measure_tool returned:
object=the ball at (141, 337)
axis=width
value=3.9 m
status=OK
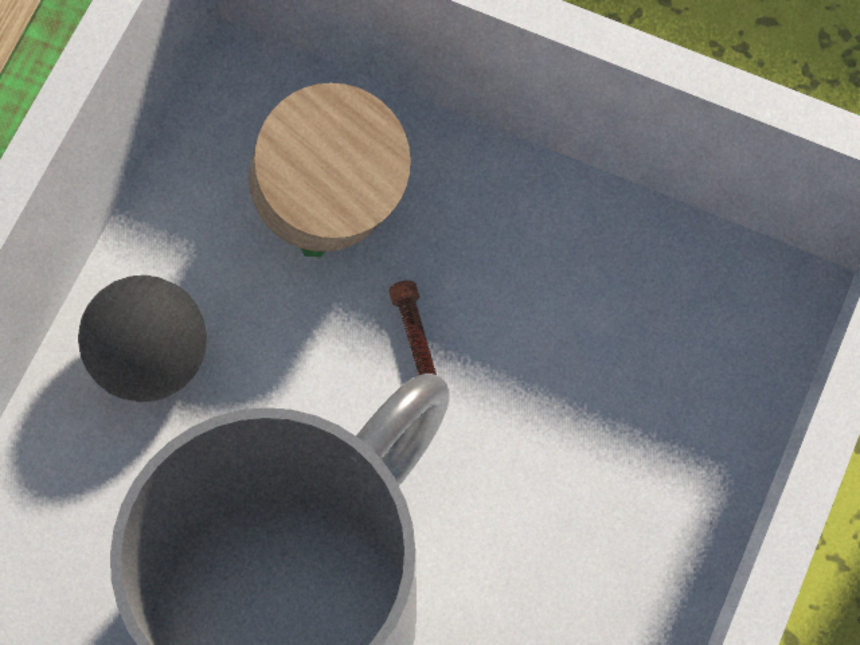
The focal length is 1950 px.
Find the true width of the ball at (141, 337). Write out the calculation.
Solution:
3.9 m can't be right, so I'll go by the picture.
Depth ≈ 60.3 cm
Edges: (78, 337), (206, 337)
Apparent size = 206 - 78 = 128 px
Real size = depth * apparent size / focal length = 60.3 * 128 / 1950 = 4.0 cm
